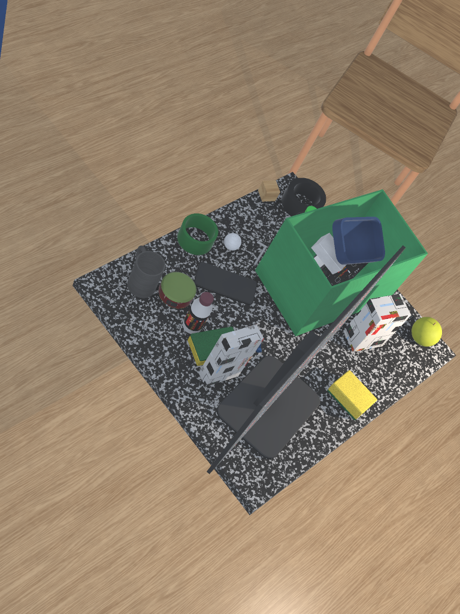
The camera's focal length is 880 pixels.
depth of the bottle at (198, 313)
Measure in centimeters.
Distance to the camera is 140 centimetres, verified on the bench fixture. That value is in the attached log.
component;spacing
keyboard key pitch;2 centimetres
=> 140 centimetres.
